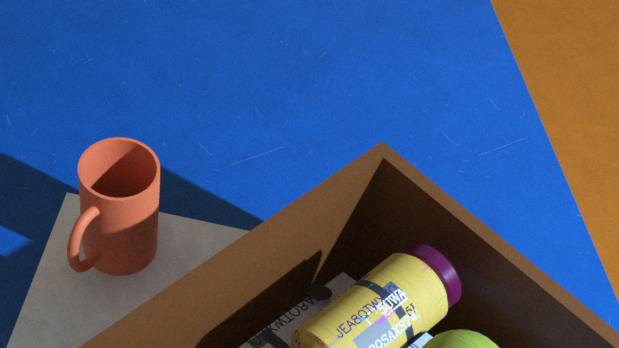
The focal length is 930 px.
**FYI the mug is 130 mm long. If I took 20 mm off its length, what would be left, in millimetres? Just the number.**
110

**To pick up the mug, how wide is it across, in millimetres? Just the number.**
69

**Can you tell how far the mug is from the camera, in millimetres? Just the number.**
802

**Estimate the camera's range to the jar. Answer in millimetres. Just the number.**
671

